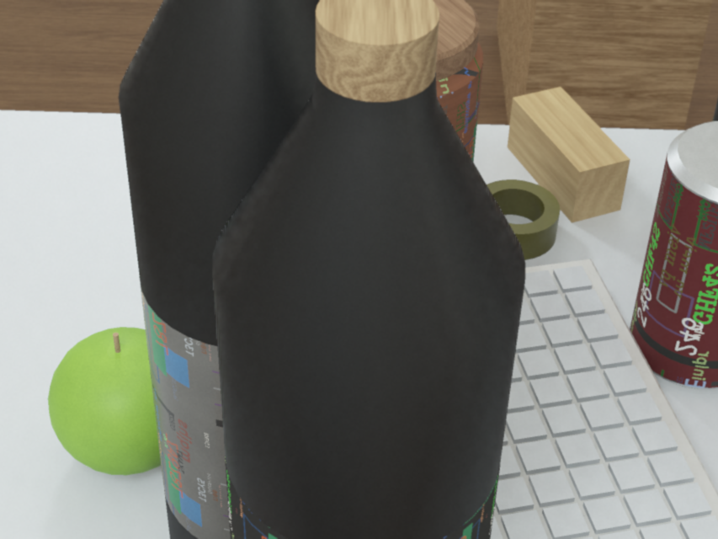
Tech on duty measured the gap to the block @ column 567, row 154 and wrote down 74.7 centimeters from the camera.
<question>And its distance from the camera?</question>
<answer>74.7 centimeters.</answer>
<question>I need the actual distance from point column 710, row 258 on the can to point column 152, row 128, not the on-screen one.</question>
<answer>29.8 centimeters.</answer>
